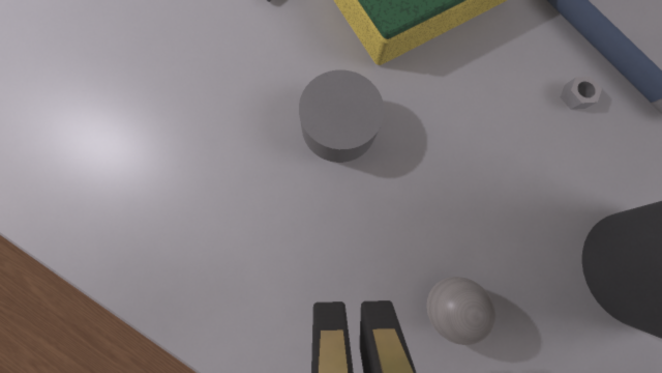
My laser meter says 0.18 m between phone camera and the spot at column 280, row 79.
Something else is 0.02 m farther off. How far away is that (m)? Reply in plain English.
That comes to 0.2 m.

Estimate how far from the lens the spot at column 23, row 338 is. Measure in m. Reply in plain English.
0.778 m.

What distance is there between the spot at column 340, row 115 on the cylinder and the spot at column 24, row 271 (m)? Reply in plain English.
It comes to 1.084 m.

